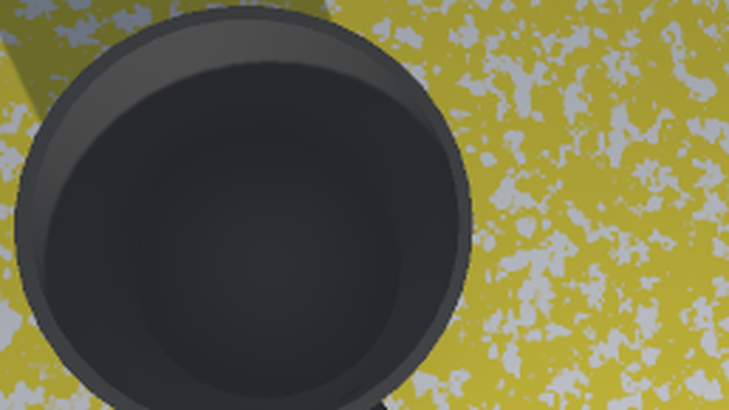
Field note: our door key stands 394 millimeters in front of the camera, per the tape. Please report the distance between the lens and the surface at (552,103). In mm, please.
Roughly 279 millimeters from the viewpoint.
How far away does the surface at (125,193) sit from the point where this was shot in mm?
Approximately 226 millimeters.
